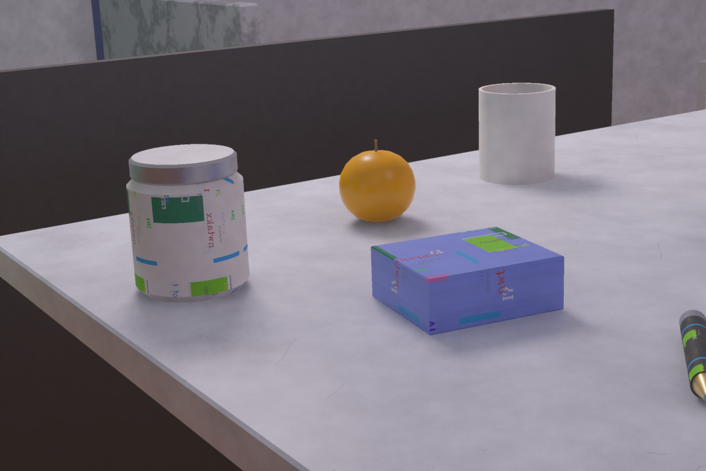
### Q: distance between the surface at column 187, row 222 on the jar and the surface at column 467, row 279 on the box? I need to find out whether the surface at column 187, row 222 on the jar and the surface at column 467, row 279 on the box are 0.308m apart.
About 0.199m

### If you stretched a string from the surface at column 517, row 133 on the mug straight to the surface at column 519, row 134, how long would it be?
About 0.002m

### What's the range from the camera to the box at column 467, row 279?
About 0.705m

